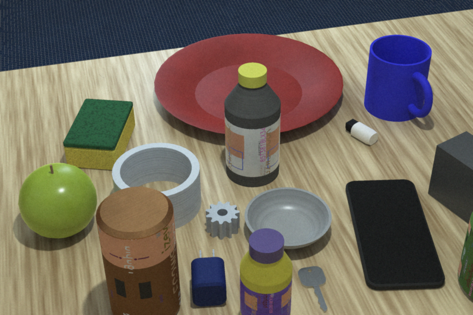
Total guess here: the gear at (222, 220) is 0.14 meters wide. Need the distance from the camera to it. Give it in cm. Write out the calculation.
Actual span ≈ 3.5 cm
Endpoints: (206, 221), (239, 219)
Span in the image = √((239 − 206)² + (221 − 219)²) = 33 px
Focal length ≈ 770 px
Distance from the camera = focal length × actual span / span in the image = 770 × 3.5 / 33 = 81.7 cm
